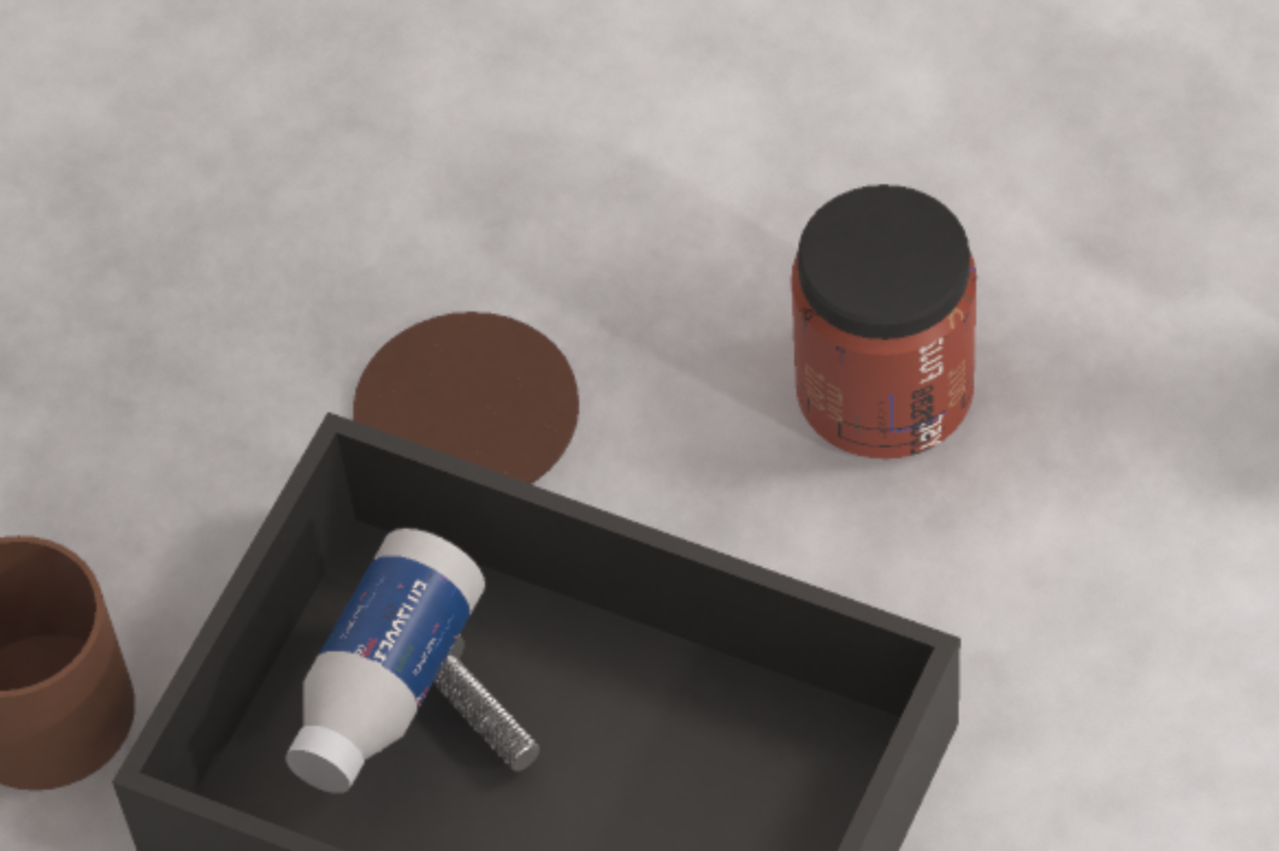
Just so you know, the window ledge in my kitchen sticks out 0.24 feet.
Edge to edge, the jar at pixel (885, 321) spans 0.3 feet.
